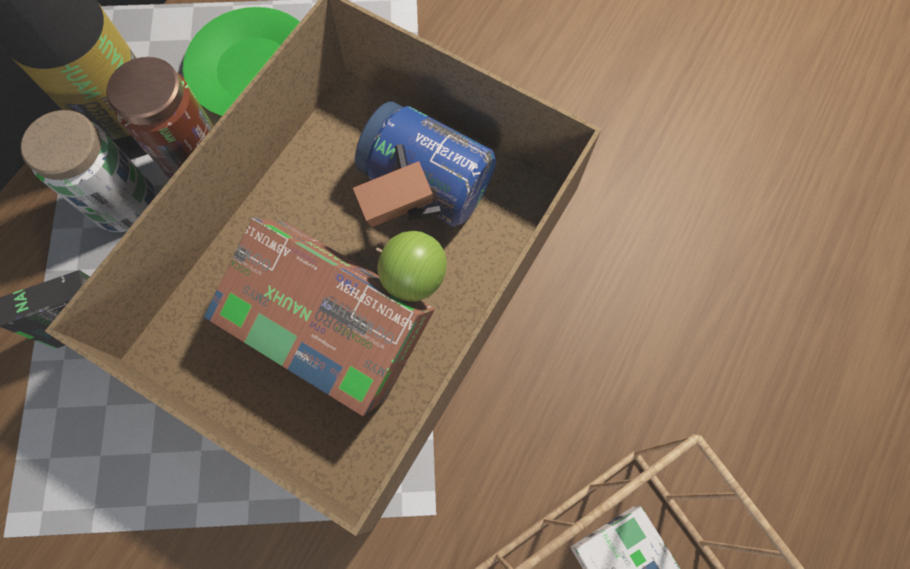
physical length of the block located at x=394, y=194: 62 millimetres.
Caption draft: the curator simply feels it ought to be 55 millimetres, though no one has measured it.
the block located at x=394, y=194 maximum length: 62 millimetres.
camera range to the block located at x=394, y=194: 567 millimetres.
